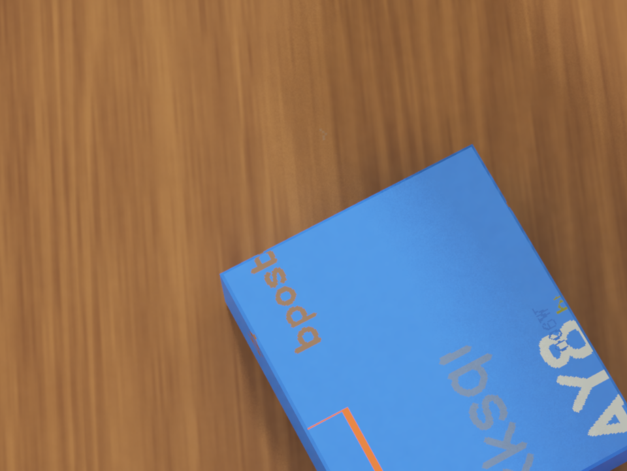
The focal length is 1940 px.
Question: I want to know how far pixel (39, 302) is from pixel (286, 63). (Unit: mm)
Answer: about 95 mm

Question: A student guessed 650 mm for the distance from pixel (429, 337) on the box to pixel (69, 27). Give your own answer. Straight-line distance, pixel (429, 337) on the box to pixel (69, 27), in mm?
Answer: about 140 mm

